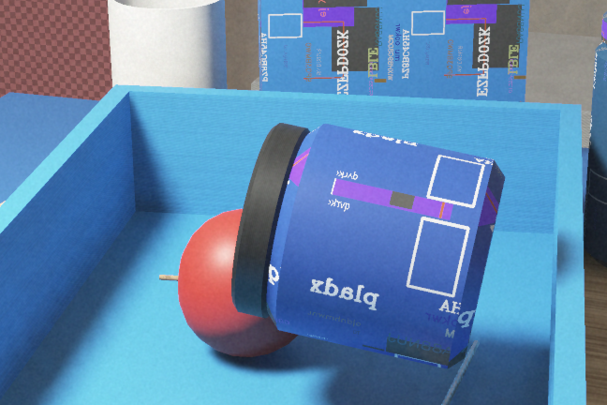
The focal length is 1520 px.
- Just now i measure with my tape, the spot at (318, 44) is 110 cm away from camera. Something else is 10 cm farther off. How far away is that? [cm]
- 120 cm
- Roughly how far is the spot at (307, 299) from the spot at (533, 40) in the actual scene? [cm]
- 255.5 cm
